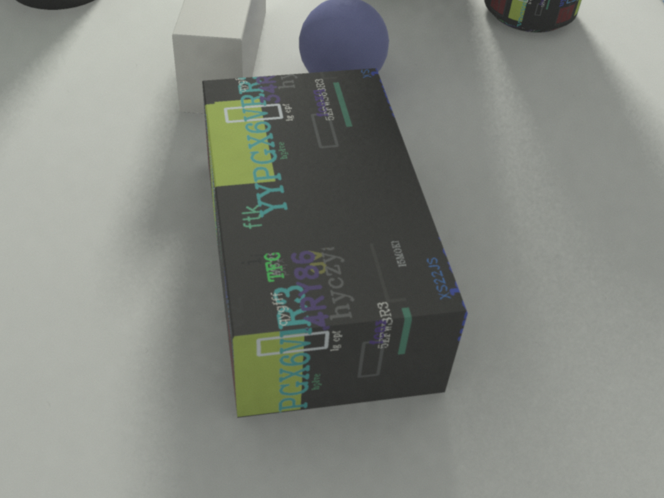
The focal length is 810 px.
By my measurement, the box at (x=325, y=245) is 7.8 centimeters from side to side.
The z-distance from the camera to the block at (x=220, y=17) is 38.8 centimeters.
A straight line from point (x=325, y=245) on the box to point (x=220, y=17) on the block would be 15.6 centimeters long.
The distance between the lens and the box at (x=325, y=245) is 28.3 centimeters.
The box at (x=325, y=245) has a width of 7.8 centimeters.
